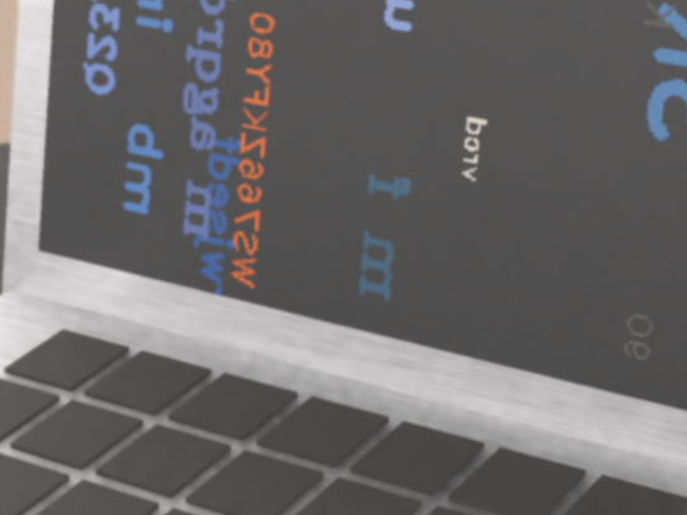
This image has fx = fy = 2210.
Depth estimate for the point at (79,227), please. 41.9 centimeters
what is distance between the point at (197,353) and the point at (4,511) 5.6 centimeters
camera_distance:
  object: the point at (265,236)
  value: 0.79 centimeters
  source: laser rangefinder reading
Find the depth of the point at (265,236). Roughly 39.4 centimeters. The 0.79 centimeters figure must have the wrong number or unit.
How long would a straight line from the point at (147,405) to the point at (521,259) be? 7.1 centimeters
